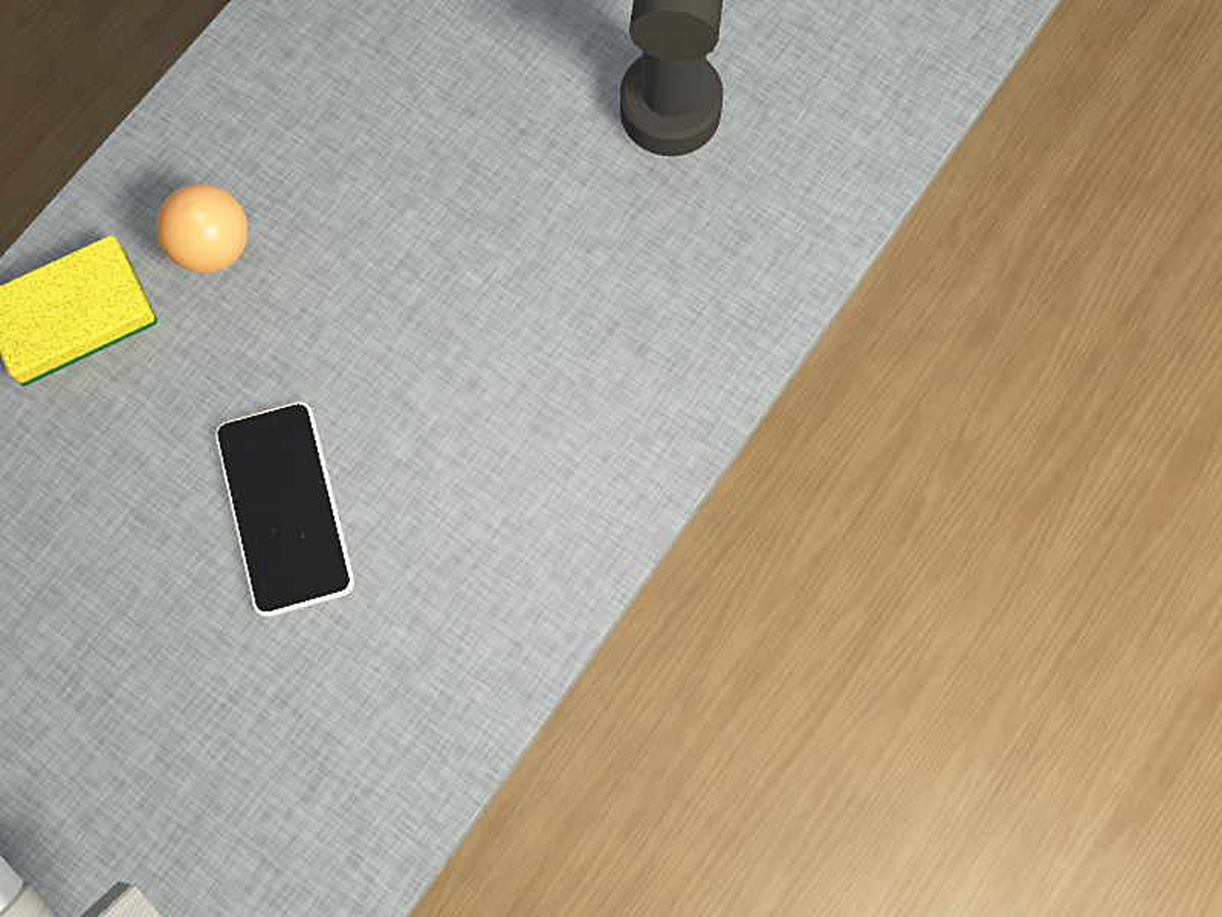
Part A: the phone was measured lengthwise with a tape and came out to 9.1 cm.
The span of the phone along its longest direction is 9.1 cm.
